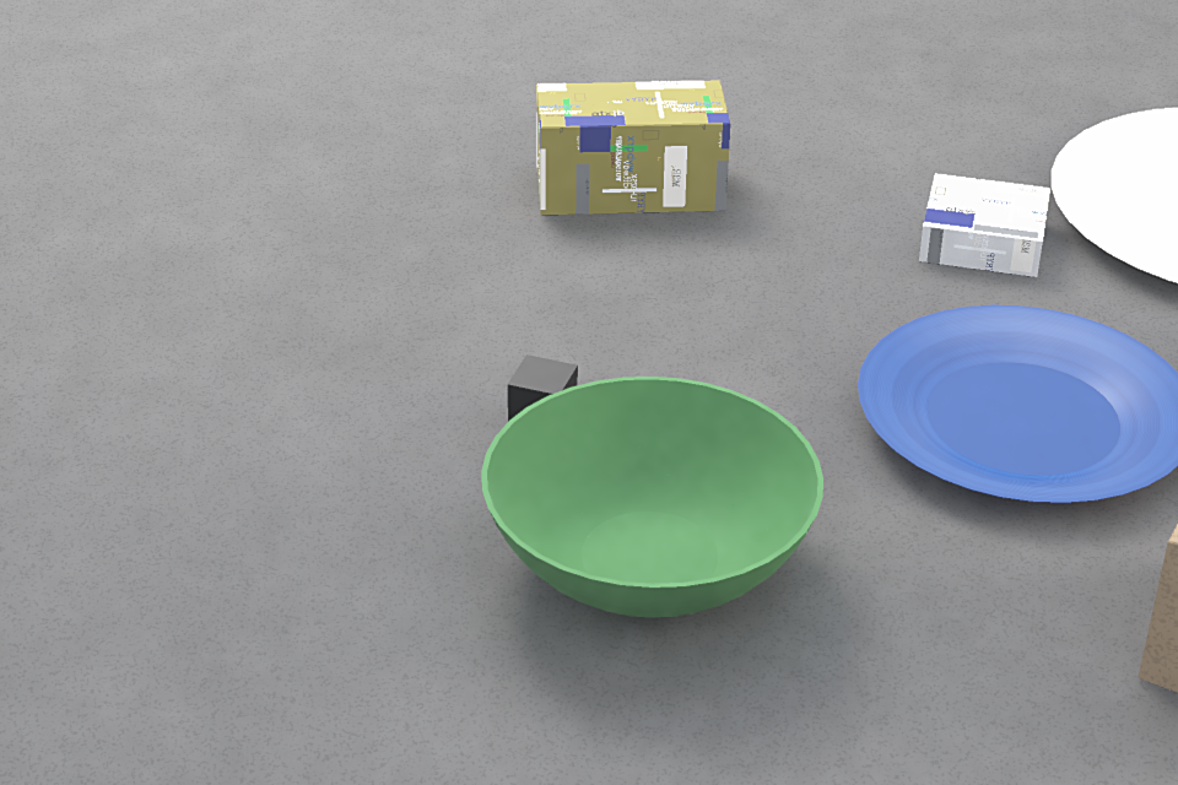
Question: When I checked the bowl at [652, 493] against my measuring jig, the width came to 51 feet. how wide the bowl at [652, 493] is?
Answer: 51 feet can't be right. It looks like about 0.6 feet.

